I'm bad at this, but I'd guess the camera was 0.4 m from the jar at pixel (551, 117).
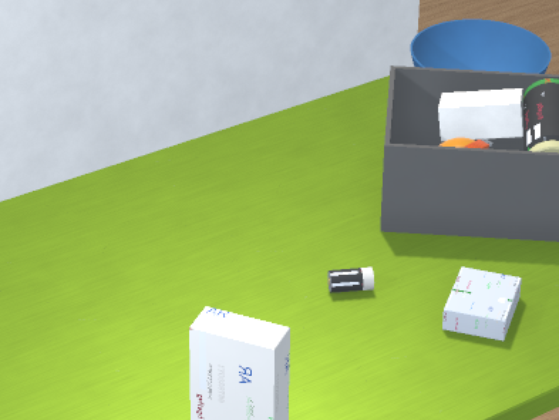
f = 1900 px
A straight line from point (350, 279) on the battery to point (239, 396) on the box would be 0.4 m long.
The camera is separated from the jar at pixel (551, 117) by 2.3 m.
